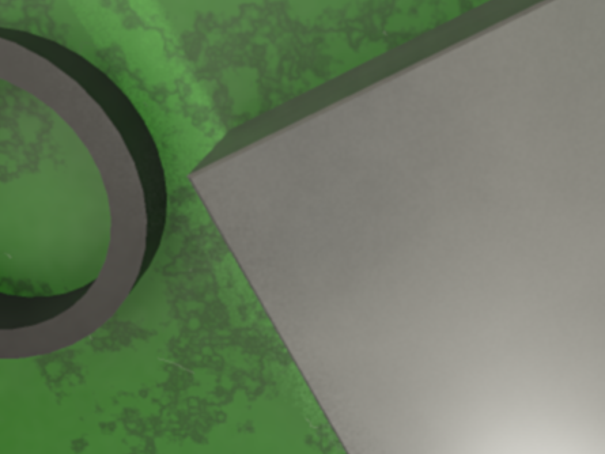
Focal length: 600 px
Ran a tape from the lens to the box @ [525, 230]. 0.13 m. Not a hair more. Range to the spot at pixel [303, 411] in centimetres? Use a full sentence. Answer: The scene depth at the spot at pixel [303, 411] is 22.2 cm.
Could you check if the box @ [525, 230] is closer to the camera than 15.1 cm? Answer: Yes
